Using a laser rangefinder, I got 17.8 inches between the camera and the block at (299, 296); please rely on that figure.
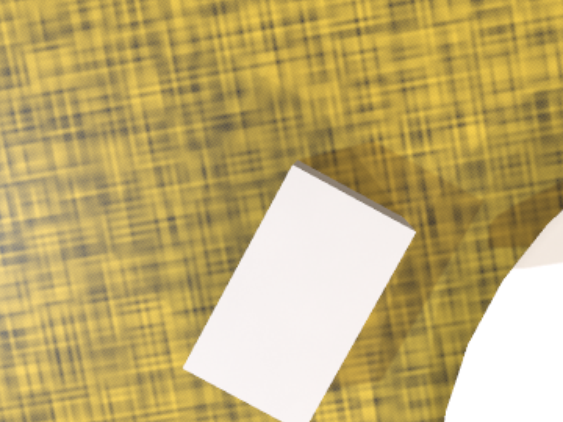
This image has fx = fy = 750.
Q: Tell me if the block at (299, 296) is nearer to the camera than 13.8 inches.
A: no
